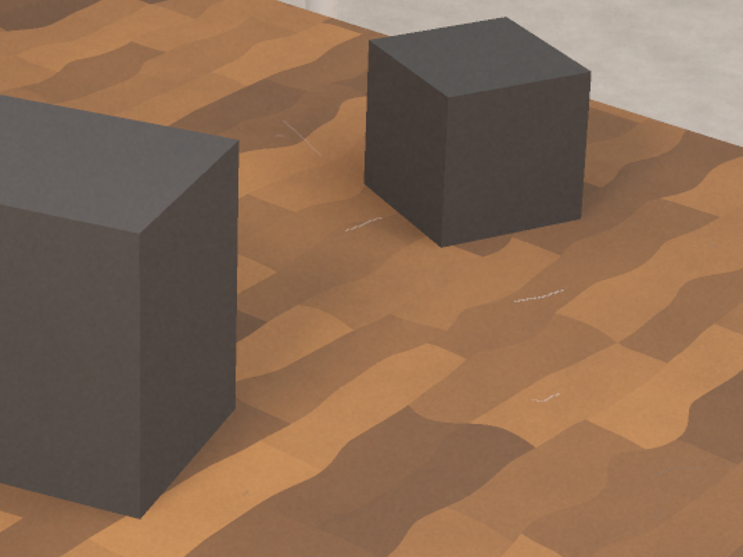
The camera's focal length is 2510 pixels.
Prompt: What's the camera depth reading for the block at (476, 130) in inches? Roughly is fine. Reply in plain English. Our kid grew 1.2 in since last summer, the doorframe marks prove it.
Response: The camera depth at the block at (476, 130) is 24 in.

